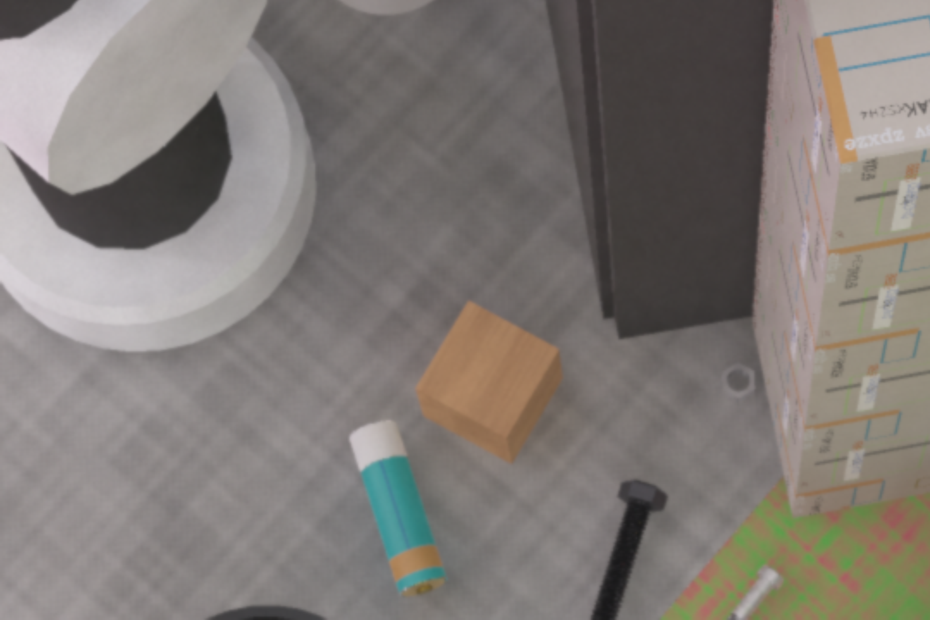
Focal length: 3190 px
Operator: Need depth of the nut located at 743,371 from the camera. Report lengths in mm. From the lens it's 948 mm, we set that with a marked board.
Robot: 948
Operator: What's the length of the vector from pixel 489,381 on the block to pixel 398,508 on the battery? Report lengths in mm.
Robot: 46
